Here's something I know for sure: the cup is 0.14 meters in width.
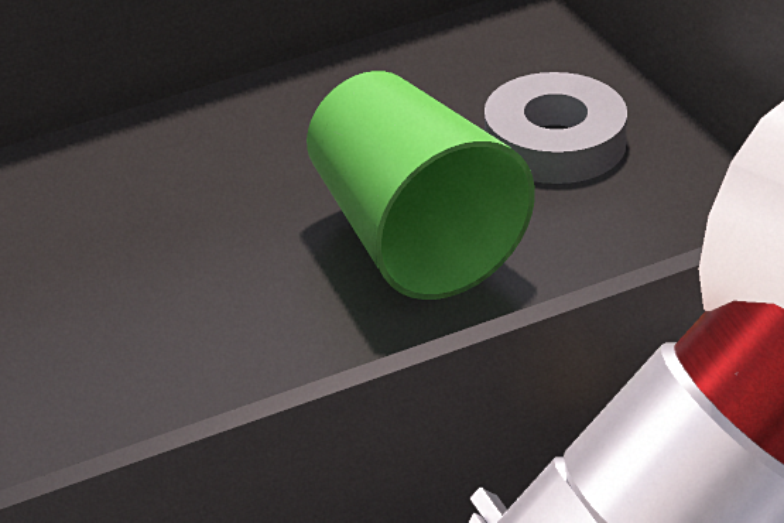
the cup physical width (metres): 0.14
